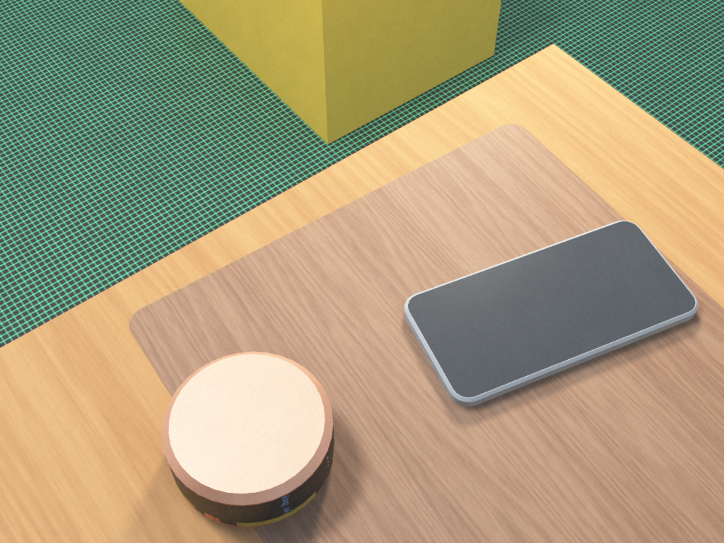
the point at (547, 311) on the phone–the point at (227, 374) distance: 18.6cm
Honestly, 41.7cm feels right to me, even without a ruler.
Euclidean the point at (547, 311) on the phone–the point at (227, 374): 18.6cm
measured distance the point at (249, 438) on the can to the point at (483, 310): 15.8cm
